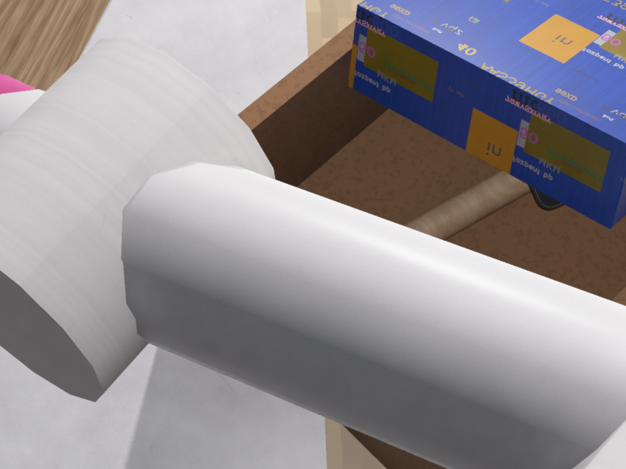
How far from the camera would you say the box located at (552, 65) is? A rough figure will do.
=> approximately 0.91 m
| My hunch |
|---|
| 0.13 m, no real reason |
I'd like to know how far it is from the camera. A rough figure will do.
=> approximately 0.91 m
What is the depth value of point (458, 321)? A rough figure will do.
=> approximately 0.48 m
